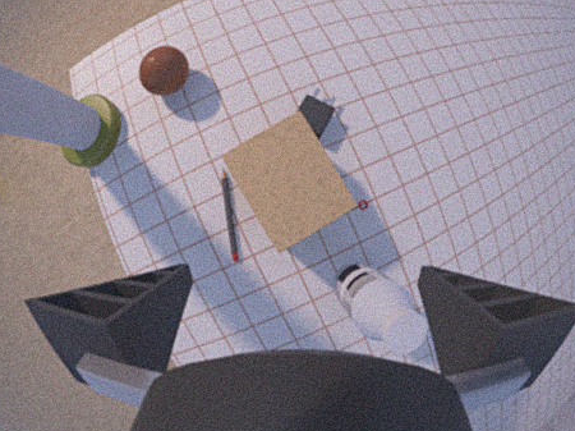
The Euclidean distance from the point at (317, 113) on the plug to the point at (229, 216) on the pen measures 137 millimeters.
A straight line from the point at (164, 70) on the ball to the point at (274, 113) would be 124 millimeters long.
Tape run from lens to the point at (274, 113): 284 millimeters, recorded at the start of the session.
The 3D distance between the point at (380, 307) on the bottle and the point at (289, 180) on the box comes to 116 millimeters.
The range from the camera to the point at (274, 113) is 284 millimeters.
